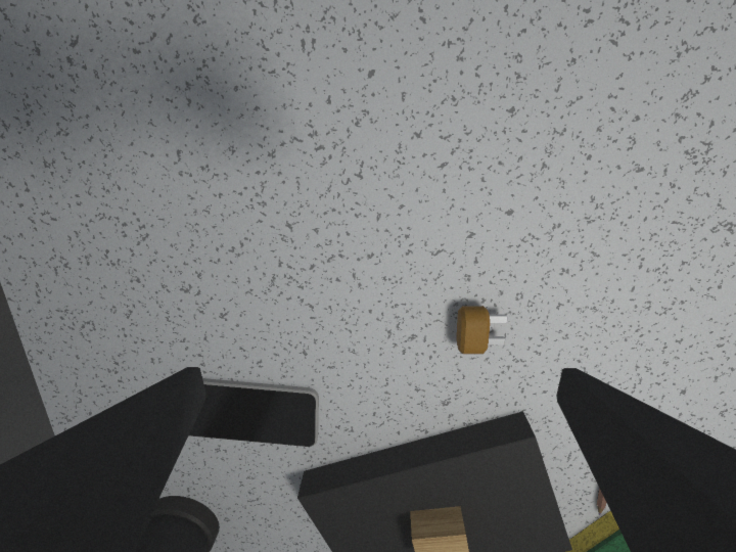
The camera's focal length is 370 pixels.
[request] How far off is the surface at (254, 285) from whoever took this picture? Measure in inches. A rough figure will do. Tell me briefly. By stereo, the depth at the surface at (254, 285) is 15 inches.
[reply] According to the information above, 15 inches.
